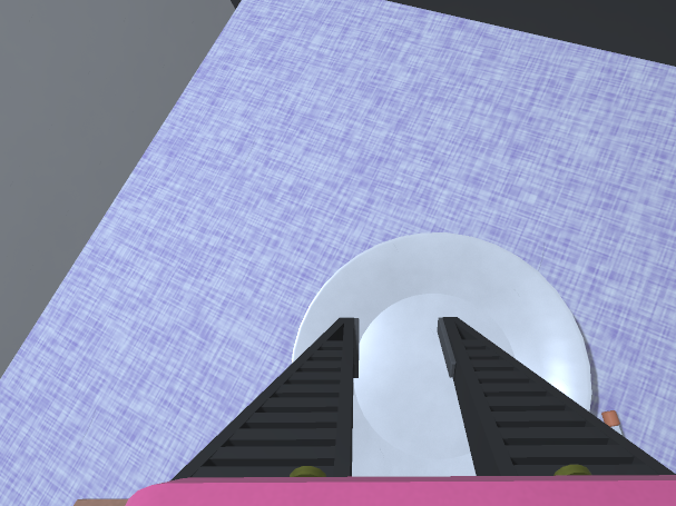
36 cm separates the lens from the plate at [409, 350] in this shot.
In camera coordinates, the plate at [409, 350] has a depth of 36 cm.
